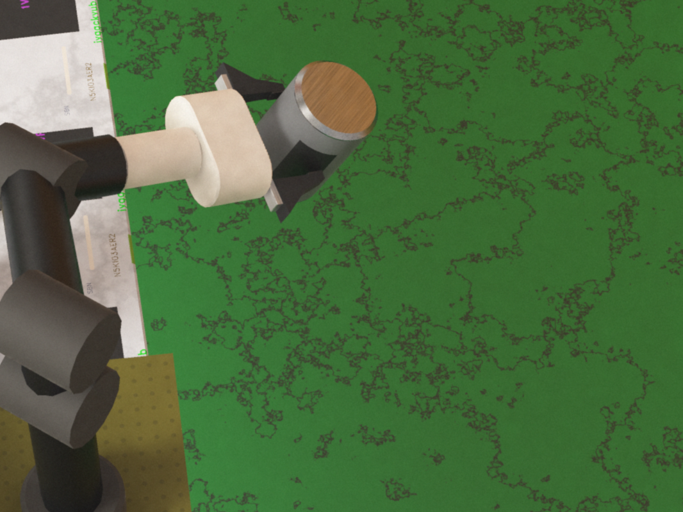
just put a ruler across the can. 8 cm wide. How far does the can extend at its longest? 11 cm
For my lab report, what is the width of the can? 8 cm
